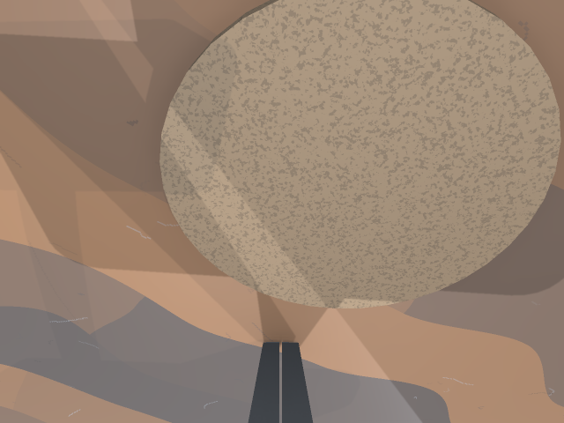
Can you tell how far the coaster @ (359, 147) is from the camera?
91mm.

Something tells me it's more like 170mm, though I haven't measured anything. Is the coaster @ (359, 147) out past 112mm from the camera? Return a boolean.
False

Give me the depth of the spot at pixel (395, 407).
180mm.

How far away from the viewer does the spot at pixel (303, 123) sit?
88mm.

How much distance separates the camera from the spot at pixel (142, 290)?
136mm.

